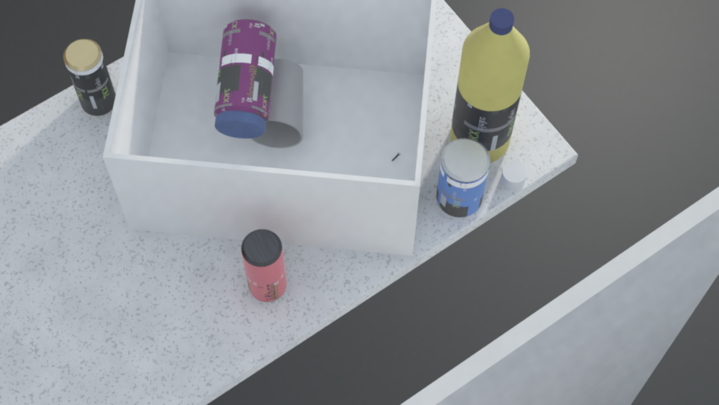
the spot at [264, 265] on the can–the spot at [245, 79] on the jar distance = 0.27 m
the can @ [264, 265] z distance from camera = 1.65 m
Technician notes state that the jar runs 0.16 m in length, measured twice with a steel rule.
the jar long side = 0.16 m
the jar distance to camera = 1.71 m
